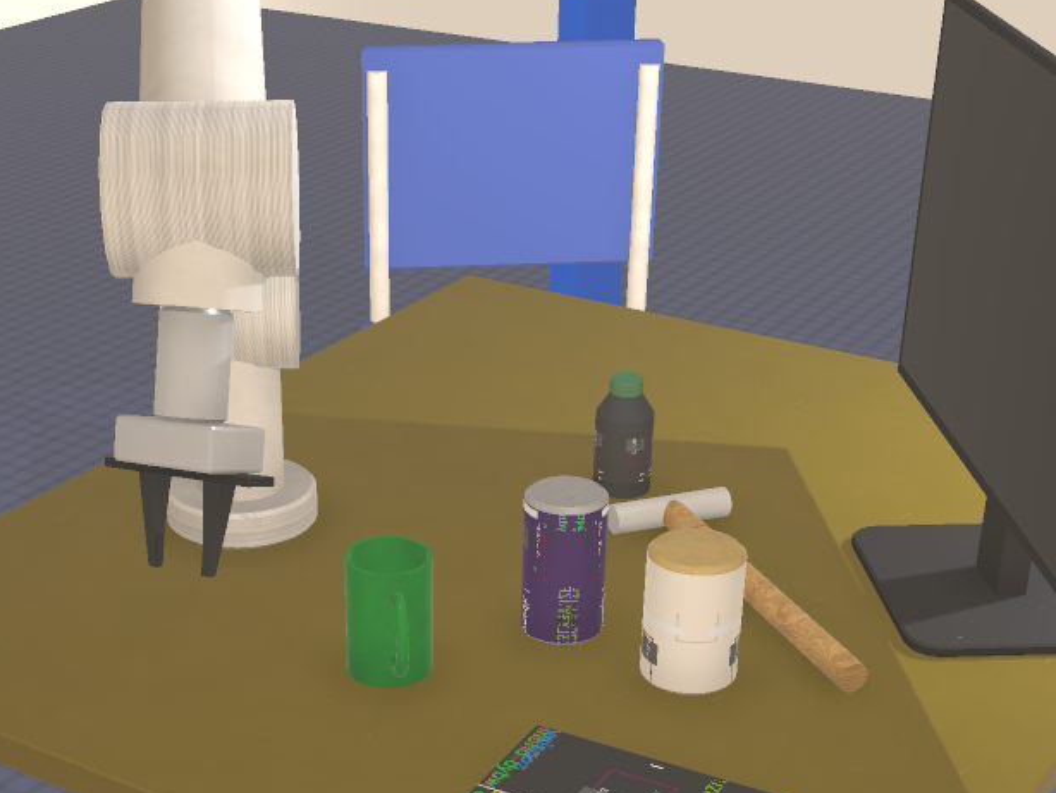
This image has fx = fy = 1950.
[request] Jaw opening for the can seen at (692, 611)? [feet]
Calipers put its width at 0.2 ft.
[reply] 0.2
